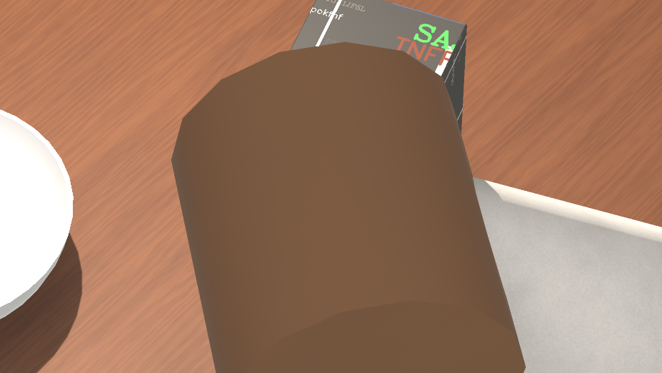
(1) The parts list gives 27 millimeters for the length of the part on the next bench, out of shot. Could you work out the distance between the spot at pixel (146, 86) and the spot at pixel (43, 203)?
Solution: Approx. 137 millimeters.
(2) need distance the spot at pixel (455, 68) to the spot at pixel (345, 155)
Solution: Approx. 896 millimeters.
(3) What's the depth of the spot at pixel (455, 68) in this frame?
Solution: Approx. 2017 millimeters.
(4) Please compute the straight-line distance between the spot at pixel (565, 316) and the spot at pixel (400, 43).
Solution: Approx. 847 millimeters.
